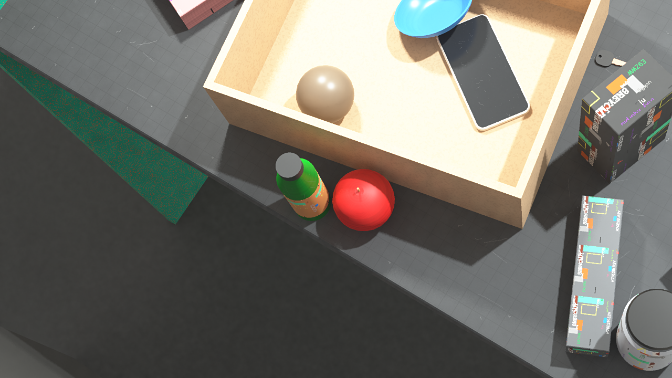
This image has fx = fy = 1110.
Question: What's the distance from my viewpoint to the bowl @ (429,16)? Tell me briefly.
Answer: Depth: 141.9 cm.

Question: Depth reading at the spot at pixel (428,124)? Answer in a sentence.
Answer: That's 138.3 cm.

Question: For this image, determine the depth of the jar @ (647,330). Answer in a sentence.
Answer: That's 114.3 cm.

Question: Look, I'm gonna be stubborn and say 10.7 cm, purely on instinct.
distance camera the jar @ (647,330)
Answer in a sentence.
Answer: It's about 114.3 cm away.

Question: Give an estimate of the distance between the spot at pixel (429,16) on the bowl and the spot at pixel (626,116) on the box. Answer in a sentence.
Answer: That's roughly 34 cm.

